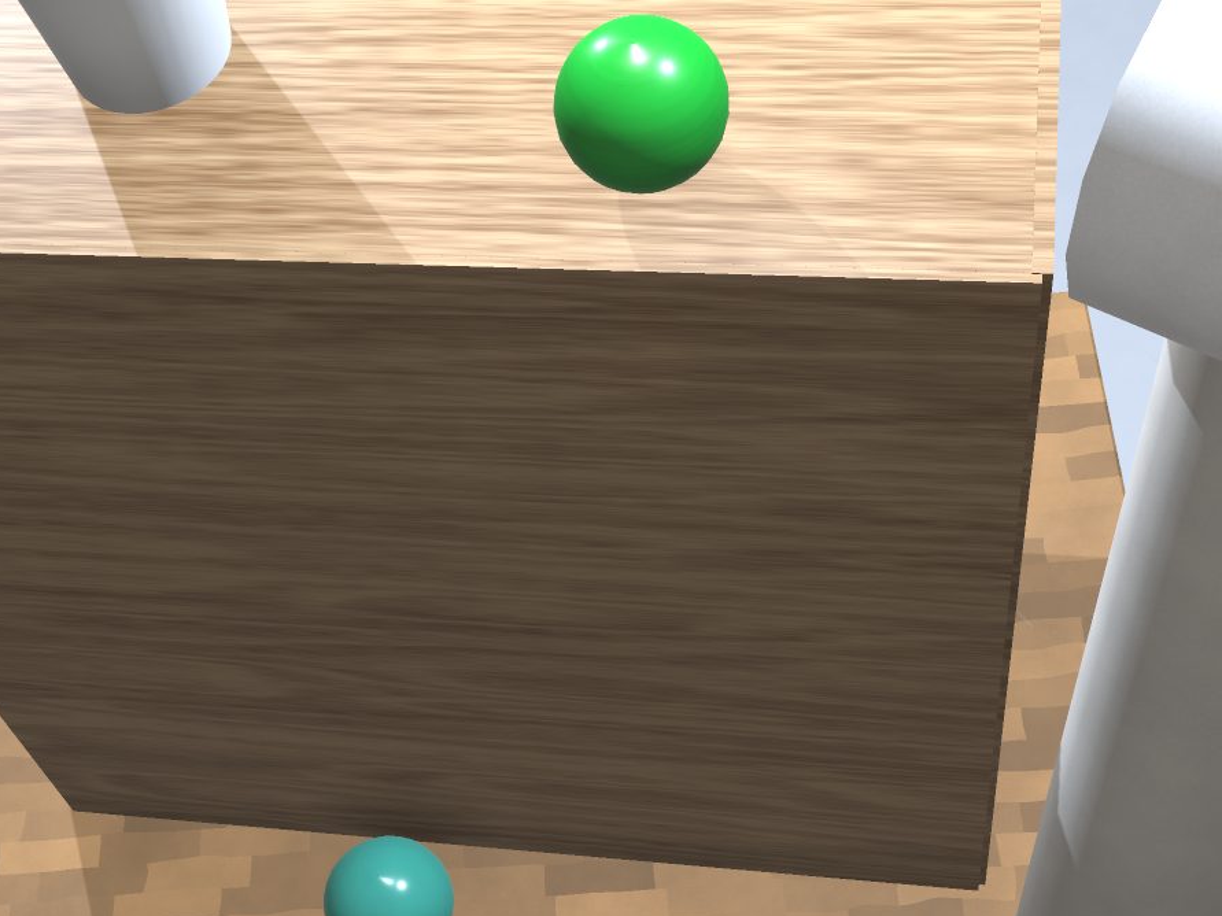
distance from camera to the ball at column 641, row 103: 63.9 centimetres
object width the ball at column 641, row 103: 5.5 centimetres
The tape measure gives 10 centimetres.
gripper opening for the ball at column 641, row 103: 10 centimetres
